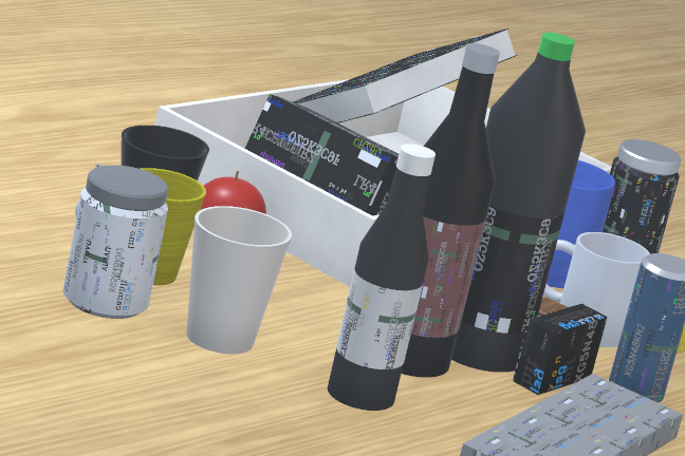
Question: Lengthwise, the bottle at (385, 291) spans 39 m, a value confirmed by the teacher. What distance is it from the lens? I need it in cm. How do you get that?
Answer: 39 m can't be right, so I'll go by the picture.
Actual span ≈ 23.5 cm
Edge pixels: (358, 407), (419, 146)
Span in pixels = √((419 − 358)² + (407 − 146)²) = 268 px
Focal length ≈ 2460 px
Depth = focal length × actual span / span in pixels = 2460 × 23.5 / 268 = 215.7 cm
